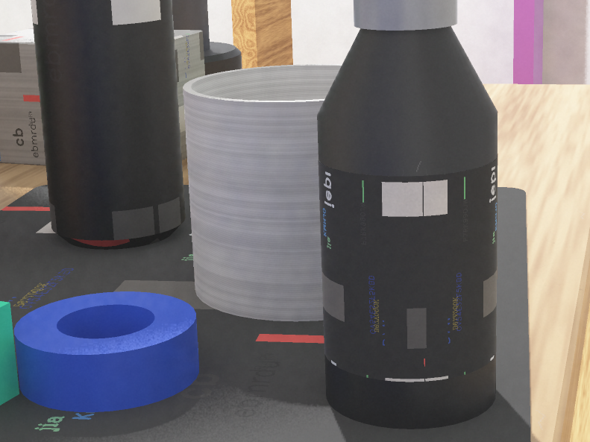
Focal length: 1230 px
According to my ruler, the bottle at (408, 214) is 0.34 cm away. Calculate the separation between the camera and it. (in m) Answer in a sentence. I think there's been a mix-up: it looks like 0.34 m, not 0.34 cm.
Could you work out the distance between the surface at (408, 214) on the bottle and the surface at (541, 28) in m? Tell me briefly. Around 2.87 m, point to point.
